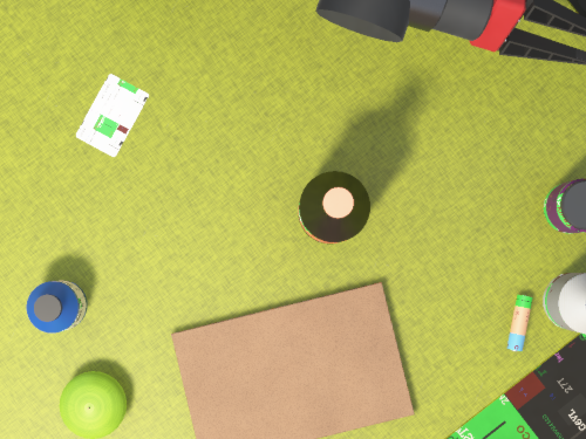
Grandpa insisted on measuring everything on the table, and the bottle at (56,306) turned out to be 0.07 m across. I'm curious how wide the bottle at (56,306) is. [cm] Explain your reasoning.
Physical size ≈ 7.0 cm (given)
There's nothing to calculate: the width is 7.0 cm.
